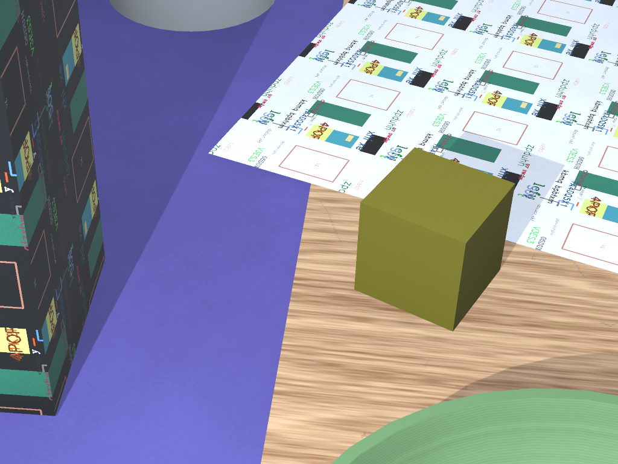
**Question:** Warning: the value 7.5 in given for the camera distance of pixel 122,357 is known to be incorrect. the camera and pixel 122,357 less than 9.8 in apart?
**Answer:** No.

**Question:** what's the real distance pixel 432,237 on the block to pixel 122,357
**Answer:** About 3.8 in, straight-line.

